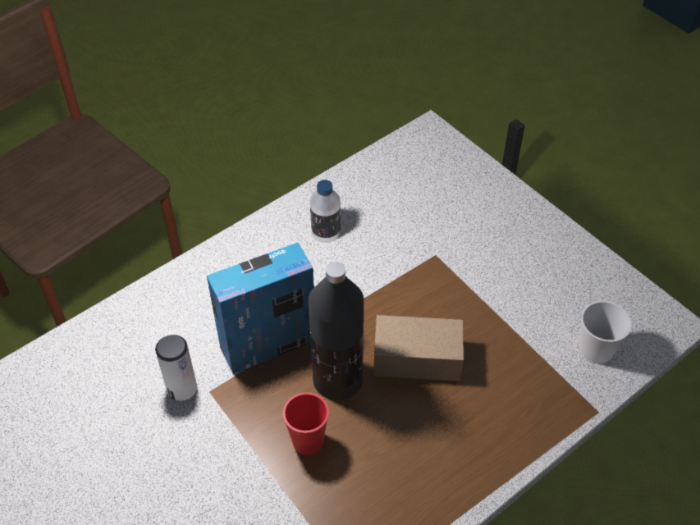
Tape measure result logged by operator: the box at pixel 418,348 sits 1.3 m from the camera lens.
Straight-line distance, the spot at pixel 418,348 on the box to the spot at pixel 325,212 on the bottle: 0.27 m.
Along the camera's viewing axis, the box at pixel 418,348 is 1.3 m out.
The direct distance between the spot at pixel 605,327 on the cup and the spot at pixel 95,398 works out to 0.72 m.
